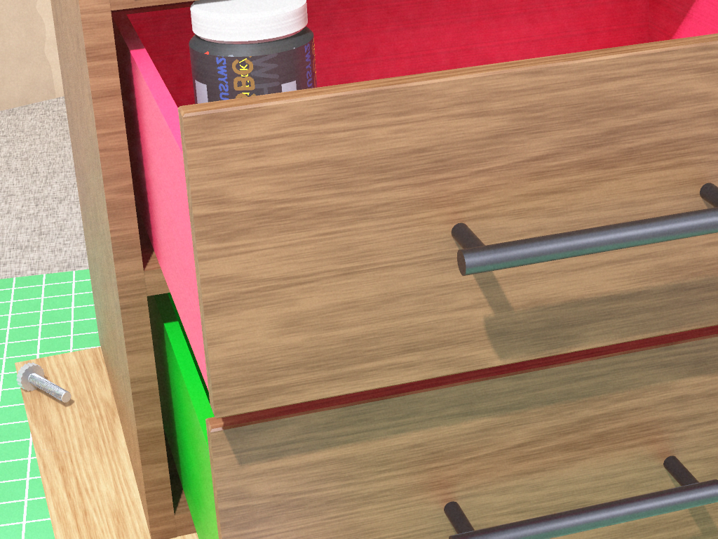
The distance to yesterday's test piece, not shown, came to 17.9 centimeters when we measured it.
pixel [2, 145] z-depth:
349.2 centimeters.
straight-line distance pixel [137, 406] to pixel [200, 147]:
26.3 centimeters.
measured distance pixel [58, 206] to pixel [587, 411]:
254.5 centimeters.
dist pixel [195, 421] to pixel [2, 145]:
291.1 centimeters.
